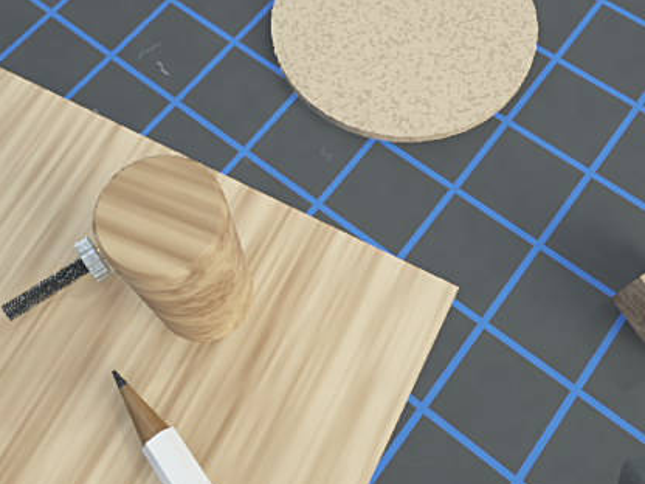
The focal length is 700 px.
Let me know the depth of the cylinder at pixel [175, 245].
15.4 cm

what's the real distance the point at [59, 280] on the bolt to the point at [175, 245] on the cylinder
7.4 cm

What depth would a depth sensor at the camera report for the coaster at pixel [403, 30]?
24.7 cm

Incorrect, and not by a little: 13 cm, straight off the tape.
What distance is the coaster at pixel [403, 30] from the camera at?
13 cm

